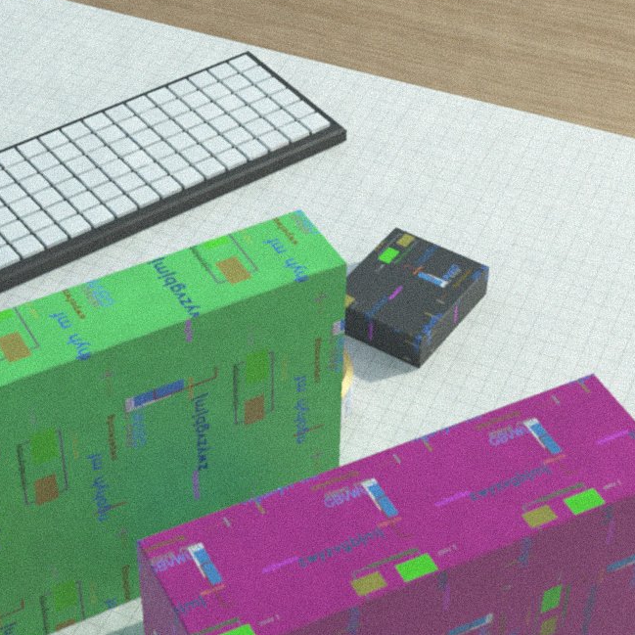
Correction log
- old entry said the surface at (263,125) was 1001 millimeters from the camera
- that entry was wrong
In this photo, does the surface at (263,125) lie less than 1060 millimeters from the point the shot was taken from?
No.
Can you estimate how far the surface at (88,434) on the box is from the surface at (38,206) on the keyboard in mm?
374 millimeters or so.
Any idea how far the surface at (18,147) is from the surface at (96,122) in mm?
That's roughly 63 millimeters.
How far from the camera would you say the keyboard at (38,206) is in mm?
It's roughly 1204 millimeters from the lens.
